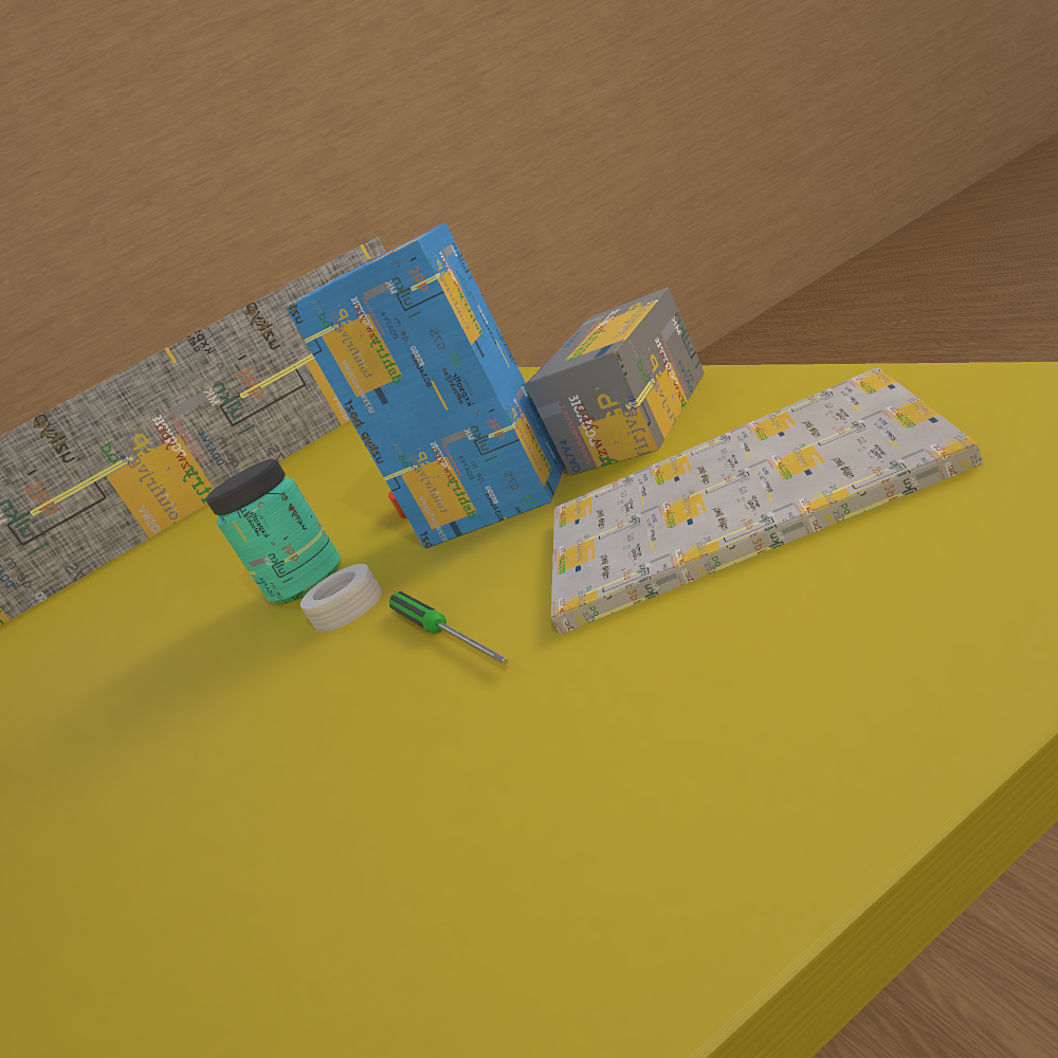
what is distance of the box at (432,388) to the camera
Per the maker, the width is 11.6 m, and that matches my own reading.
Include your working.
11.6 m can't be right, so I'll go by the picture.
Real size ≈ 11.6 cm
Opposite edges: (357, 432), (512, 355)
Apparent size = √((512 - 357)² + (432 - 355)²) = 173 px
Focal length ≈ 920 px
Distance from the camera = focal length · real size / apparent size = 920 · 11.6 / 173 = 61.7 cm
